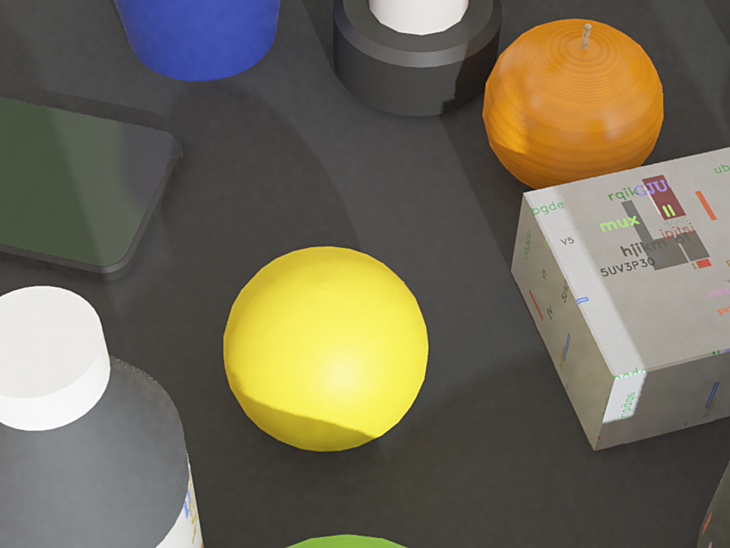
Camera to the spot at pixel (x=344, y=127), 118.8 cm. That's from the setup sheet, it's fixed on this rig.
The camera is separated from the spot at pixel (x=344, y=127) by 118.8 cm.
